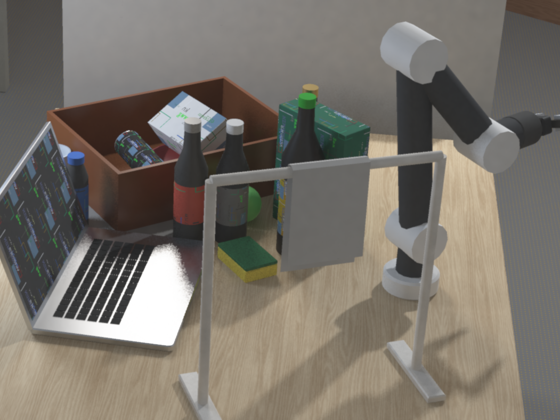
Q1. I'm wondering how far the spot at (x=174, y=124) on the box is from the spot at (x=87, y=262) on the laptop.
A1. Roughly 0.4 m in a straight line.

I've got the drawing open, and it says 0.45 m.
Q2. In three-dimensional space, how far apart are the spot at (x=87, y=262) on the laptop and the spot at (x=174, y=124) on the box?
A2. 0.45 m, going by the figure you gave.

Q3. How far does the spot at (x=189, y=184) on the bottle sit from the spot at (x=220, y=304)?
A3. I get 0.27 m.

